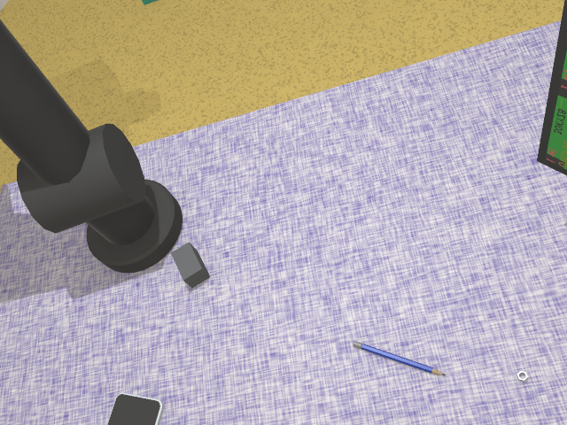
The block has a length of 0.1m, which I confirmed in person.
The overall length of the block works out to 0.1m.
